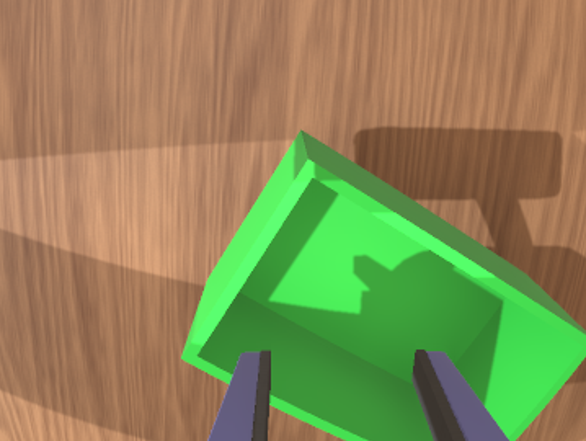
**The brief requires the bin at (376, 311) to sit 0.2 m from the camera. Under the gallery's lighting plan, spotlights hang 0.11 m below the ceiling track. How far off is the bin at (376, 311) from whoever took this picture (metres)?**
Approximately 0.21 m.

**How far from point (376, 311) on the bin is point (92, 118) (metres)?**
Approximately 0.13 m.

